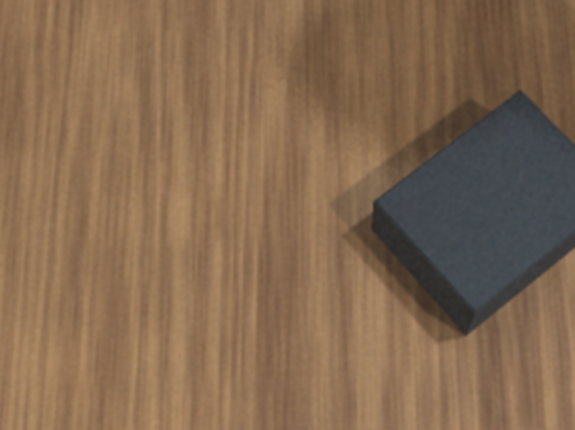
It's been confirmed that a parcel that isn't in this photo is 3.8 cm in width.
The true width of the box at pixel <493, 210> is 6.6 cm.
